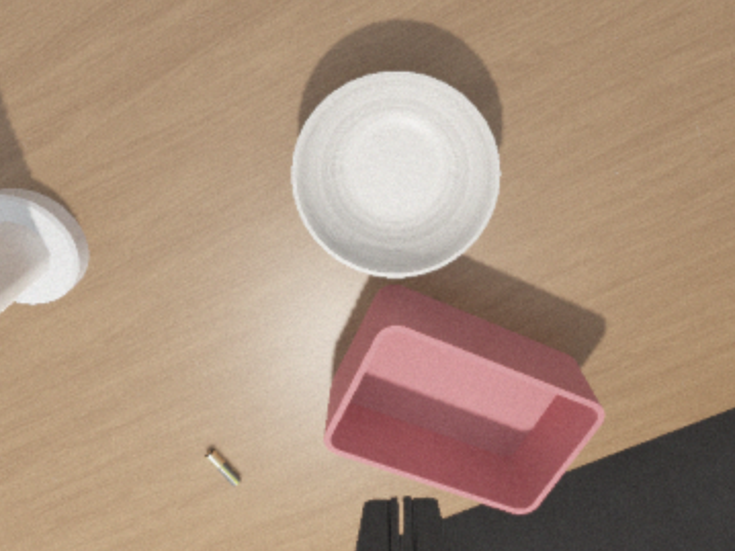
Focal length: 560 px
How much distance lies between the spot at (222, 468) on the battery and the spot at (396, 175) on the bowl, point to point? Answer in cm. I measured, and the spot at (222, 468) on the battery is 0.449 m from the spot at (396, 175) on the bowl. 44.9 cm
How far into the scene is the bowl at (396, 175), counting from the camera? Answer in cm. approximately 58.9 cm
